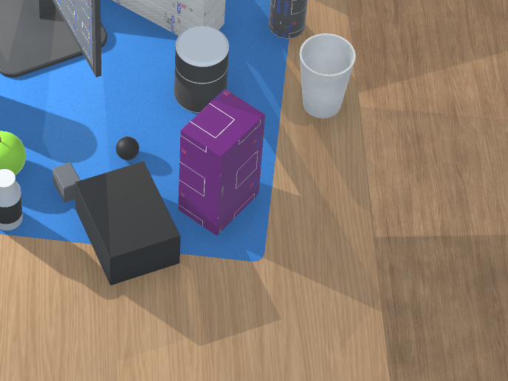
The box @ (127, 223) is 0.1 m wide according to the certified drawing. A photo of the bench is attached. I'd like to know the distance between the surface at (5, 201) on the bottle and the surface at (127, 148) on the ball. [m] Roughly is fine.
0.2 m.
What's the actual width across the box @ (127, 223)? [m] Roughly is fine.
0.1 m.
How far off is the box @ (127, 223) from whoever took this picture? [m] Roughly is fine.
2.5 m.
